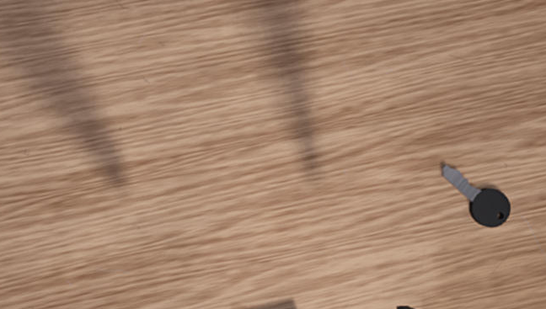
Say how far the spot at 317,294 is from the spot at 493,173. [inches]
4.7
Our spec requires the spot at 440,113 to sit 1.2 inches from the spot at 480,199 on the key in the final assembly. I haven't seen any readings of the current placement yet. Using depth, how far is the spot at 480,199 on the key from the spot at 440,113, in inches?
2
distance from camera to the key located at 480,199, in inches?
8.6
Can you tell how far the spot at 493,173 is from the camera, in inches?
8.8
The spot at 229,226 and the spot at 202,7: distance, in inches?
4.8
